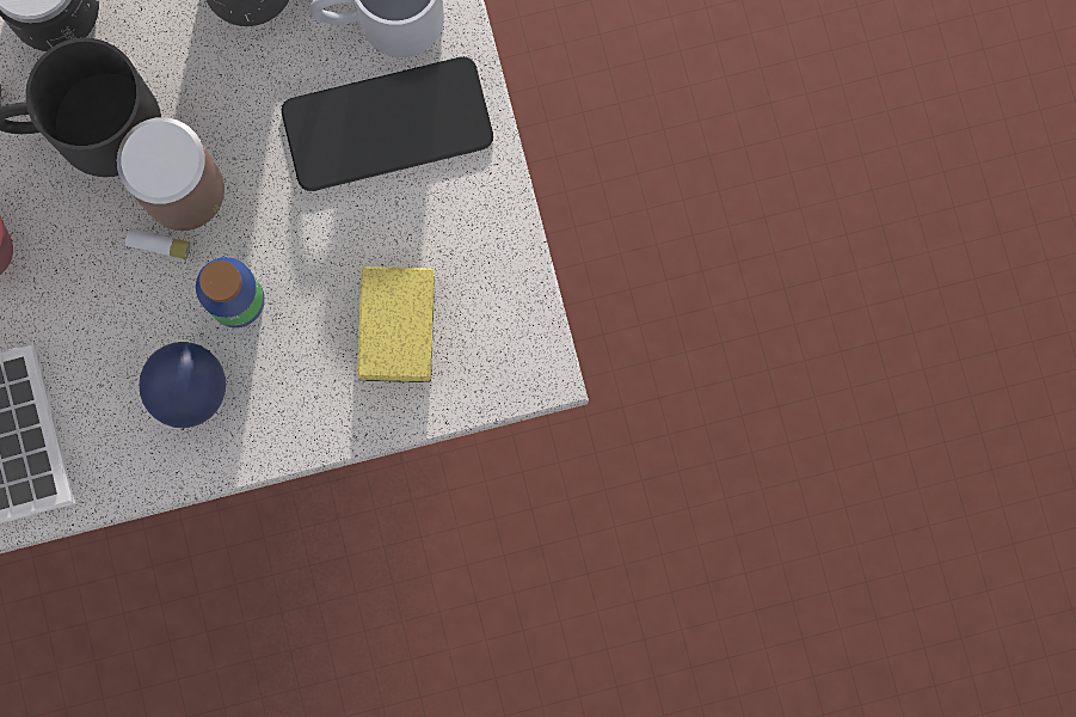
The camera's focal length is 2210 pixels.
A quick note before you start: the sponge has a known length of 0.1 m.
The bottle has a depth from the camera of 1.9 m.
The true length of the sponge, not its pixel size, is 0.1 m.
